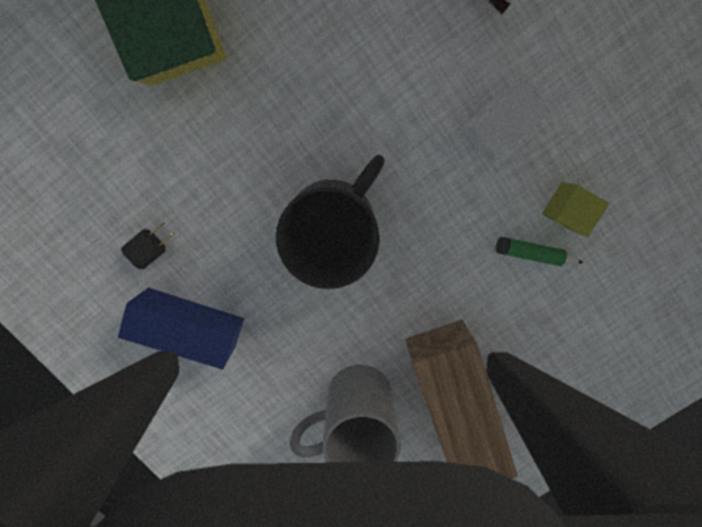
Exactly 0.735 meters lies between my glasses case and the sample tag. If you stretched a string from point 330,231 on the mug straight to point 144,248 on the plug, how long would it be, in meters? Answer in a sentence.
The vector from point 330,231 on the mug to point 144,248 on the plug has a length of 0.17 meters.
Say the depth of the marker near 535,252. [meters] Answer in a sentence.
The distance between the lens and the marker near 535,252 is 0.451 meters.
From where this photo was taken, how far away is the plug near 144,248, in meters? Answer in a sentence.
The distance from the camera to the plug near 144,248 is 0.447 meters.
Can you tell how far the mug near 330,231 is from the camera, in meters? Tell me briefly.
The depth of the mug near 330,231 is 0.459 meters.
